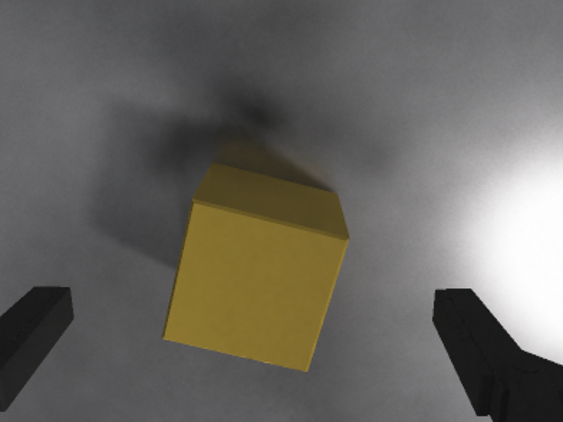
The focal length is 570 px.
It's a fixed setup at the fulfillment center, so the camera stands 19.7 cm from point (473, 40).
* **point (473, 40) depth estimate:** 19.7 cm
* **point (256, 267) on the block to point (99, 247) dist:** 8.1 cm
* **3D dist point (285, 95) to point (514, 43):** 8.1 cm
